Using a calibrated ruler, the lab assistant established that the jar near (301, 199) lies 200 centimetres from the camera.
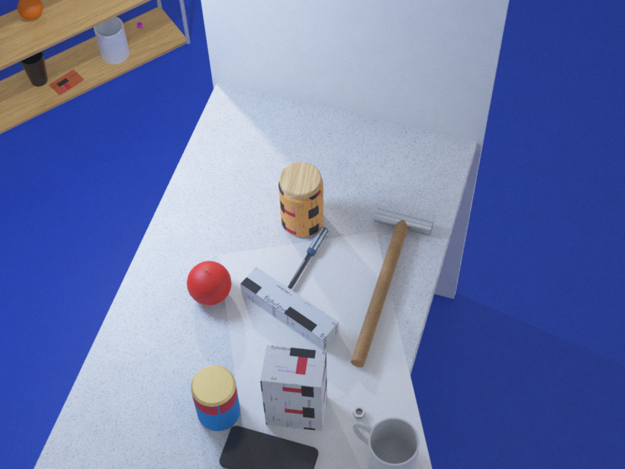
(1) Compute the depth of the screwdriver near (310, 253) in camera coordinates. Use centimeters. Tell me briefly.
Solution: That's 207 centimetres.
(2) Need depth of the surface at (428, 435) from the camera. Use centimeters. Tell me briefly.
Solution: The camera is 256 centimetres from the surface at (428, 435).
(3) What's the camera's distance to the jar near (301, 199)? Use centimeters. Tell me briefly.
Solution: It's 200 centimetres away.
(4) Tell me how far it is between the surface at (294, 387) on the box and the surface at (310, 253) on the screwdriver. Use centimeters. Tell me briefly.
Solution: Straight line: 38 centimetres.
